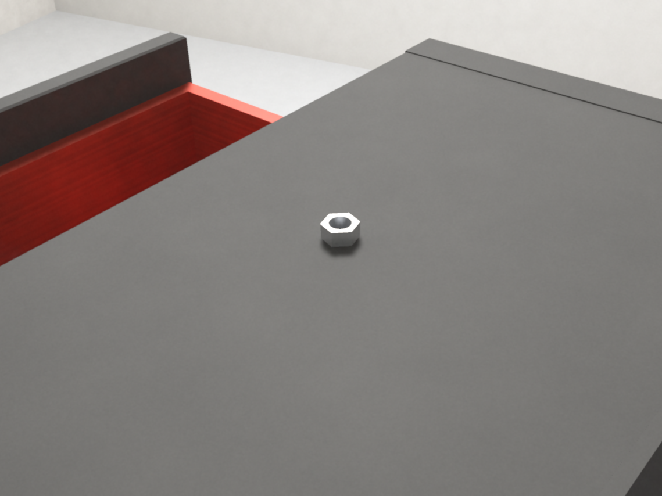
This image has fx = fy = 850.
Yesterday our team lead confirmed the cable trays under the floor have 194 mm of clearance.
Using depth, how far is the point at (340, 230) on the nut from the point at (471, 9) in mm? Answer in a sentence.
The 3D distance between the point at (340, 230) on the nut and the point at (471, 9) comes to 3132 mm.

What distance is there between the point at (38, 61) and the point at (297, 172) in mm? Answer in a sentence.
The segment joining the point at (38, 61) and the point at (297, 172) has a length of 3744 mm.

